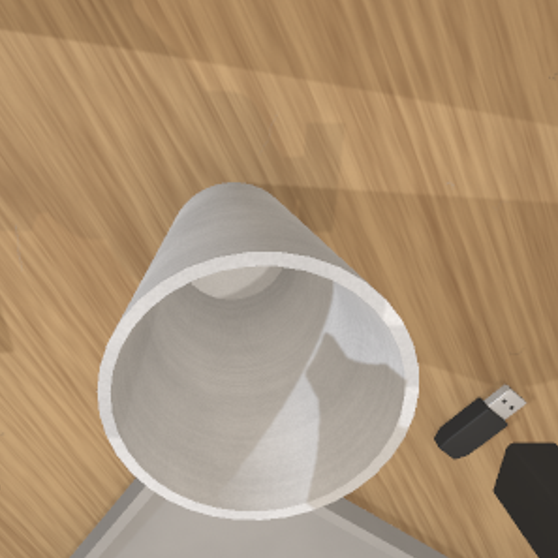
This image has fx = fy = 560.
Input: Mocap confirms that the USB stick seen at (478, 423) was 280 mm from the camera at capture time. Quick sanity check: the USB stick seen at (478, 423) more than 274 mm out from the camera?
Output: yes
